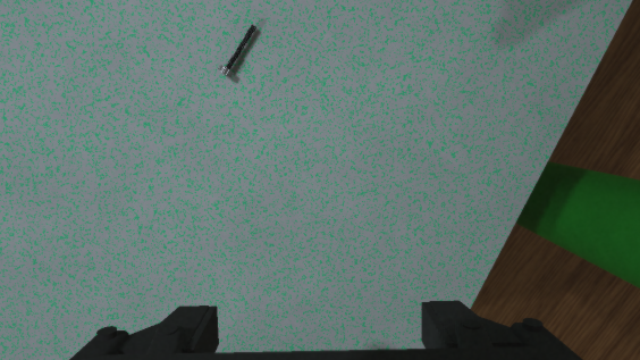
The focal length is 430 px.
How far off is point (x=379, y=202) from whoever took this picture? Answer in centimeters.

~27.4 cm.

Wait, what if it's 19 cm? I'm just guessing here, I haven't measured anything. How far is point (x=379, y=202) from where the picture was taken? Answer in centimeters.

~27.4 cm.

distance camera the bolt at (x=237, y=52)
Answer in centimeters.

~25 cm.

